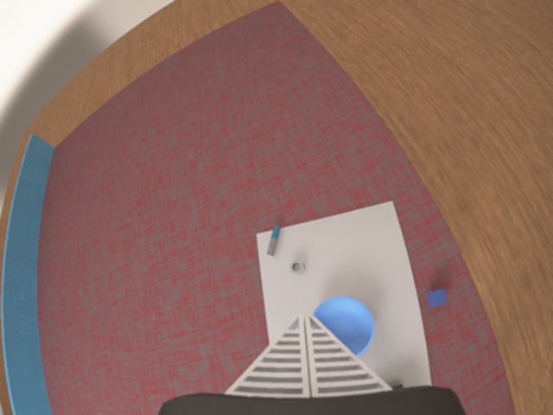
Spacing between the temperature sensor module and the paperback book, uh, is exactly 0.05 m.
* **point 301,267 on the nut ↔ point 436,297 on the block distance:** 0.18 m
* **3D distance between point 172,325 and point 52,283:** 0.46 m
